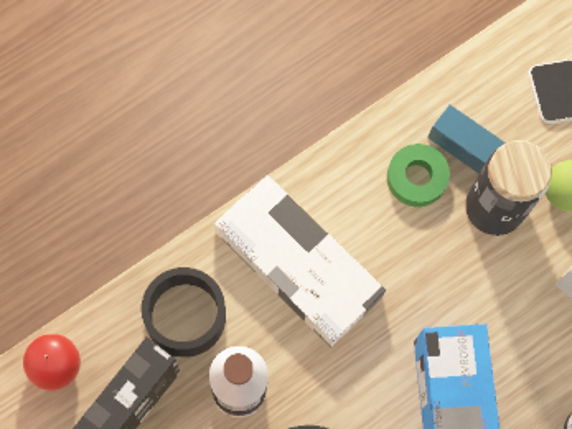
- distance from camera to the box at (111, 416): 45.9 inches
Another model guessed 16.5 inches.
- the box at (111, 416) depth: 45.9 inches
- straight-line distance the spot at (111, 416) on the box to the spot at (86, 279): 32.7 inches
